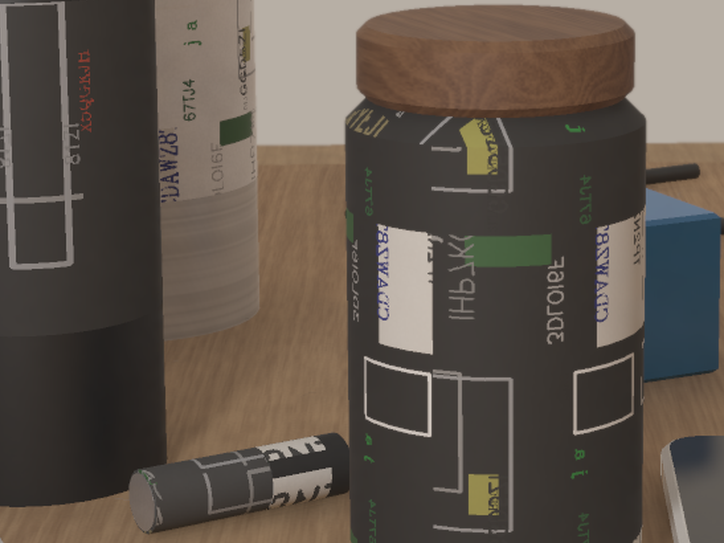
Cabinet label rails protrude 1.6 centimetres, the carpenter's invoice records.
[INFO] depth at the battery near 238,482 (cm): 55.4
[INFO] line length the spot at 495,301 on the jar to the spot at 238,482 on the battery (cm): 9.6
